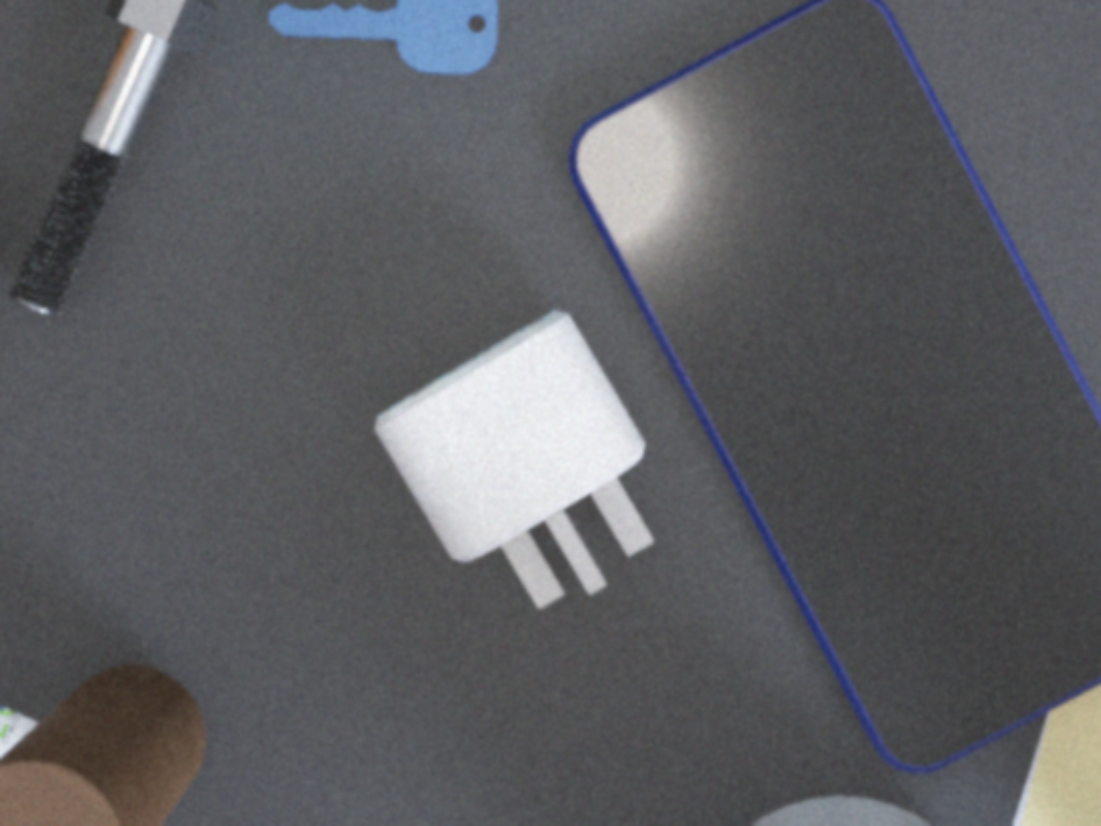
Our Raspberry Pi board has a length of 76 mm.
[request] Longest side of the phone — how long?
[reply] 157 mm
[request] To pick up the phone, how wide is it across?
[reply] 75 mm
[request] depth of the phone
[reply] 435 mm
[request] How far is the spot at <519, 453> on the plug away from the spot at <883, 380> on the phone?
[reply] 81 mm
